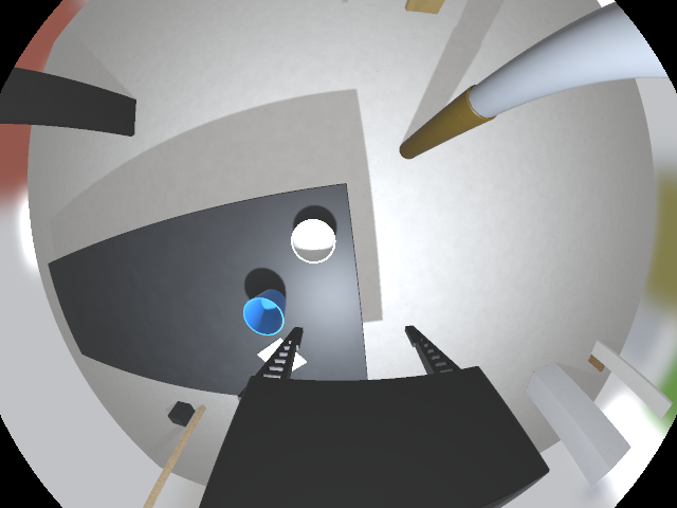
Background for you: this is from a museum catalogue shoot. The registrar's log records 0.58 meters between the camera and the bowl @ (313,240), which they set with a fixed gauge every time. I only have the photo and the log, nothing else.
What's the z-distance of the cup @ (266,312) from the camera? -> 0.62 meters.
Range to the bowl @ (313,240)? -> 0.58 meters.
